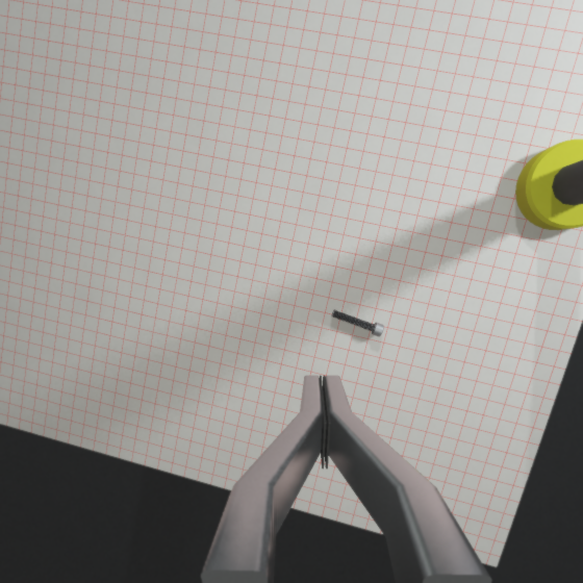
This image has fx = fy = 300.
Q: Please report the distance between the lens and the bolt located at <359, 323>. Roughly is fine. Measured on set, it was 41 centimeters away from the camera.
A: 41 centimeters
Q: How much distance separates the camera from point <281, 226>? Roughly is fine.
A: 42 centimeters
